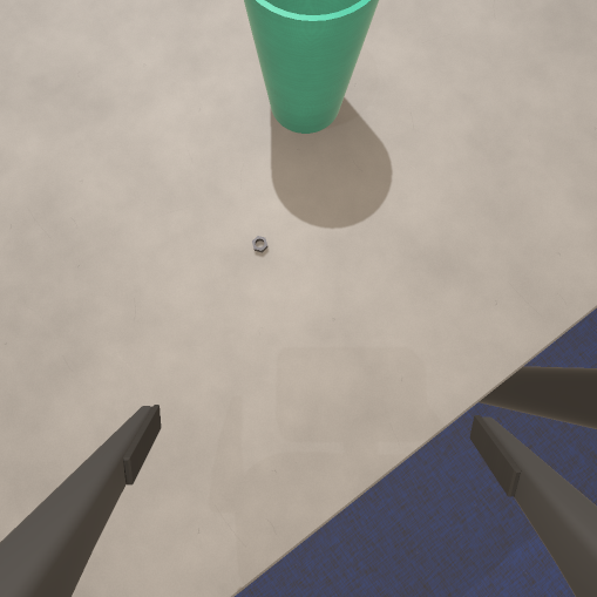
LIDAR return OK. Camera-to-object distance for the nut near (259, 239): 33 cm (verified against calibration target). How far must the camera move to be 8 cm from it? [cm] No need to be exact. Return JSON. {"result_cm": 25}
